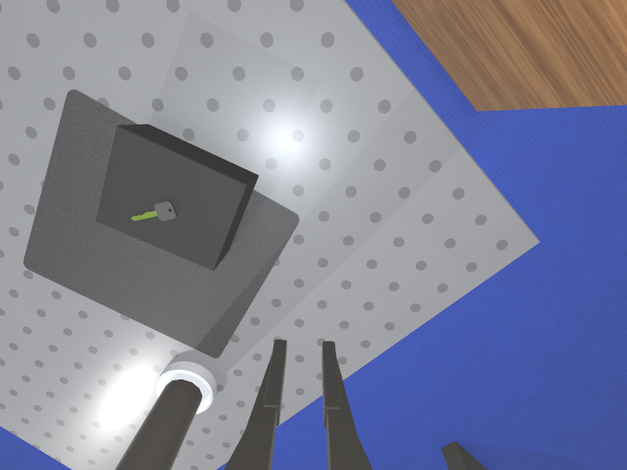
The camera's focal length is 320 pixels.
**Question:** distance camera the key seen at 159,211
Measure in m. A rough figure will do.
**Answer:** 0.34 m

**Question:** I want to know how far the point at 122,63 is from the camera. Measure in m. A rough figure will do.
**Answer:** 0.35 m

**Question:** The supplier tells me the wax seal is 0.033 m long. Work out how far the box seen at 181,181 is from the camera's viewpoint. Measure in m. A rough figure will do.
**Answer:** 0.33 m

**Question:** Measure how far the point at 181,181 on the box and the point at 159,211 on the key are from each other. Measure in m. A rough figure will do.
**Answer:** 0.04 m

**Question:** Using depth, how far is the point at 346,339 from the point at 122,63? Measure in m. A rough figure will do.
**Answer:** 0.44 m

